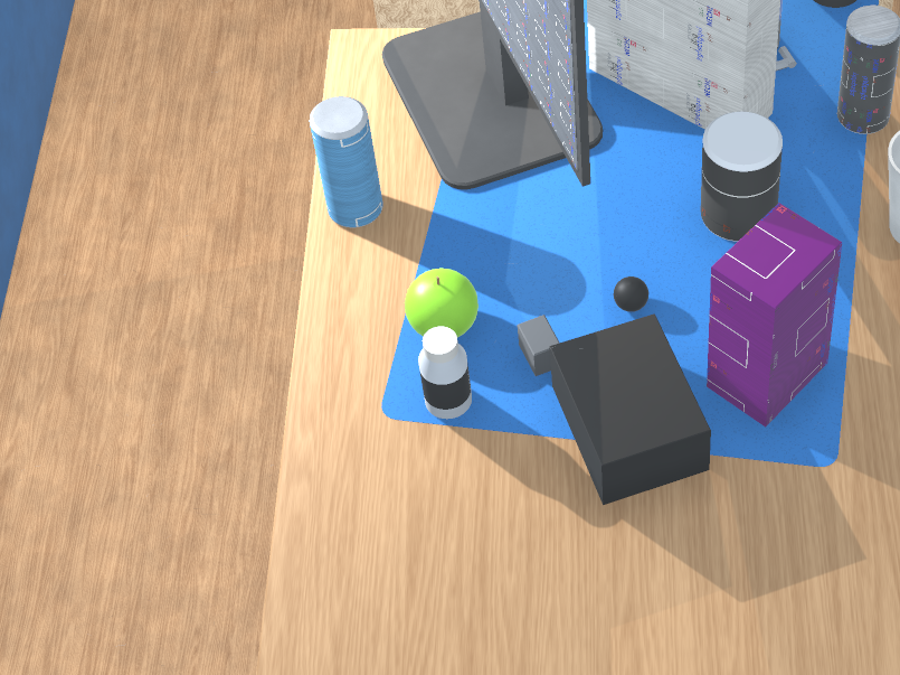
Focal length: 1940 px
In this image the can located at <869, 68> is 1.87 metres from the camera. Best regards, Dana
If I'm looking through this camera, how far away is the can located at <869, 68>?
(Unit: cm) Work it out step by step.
Depth = 187.0 cm (your figure)
So the depth is 187.0 cm.
